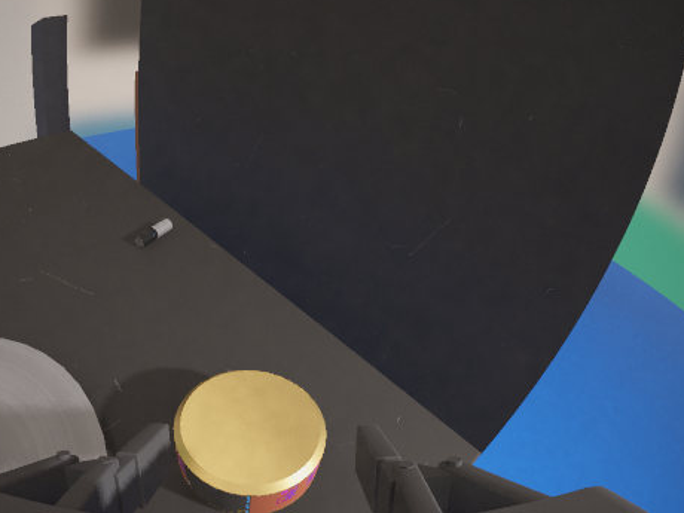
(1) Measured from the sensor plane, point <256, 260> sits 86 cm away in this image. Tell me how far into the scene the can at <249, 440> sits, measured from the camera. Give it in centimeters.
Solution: Around 22.4 cm
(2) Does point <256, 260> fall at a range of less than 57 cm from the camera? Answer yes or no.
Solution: No
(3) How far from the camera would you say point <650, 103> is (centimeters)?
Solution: Around 31.3 cm
